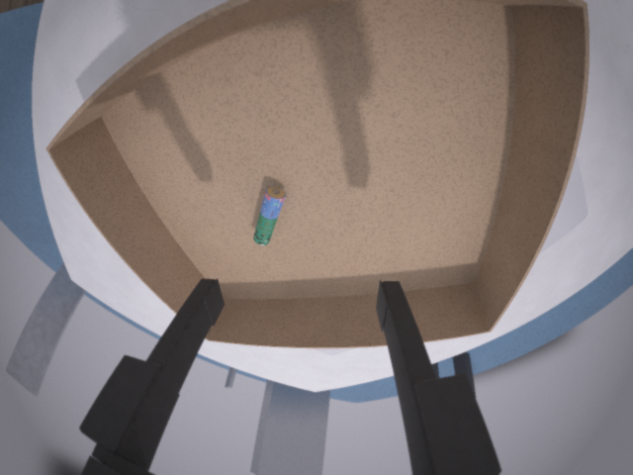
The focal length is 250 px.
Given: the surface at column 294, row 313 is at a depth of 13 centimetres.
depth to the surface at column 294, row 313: 13 centimetres
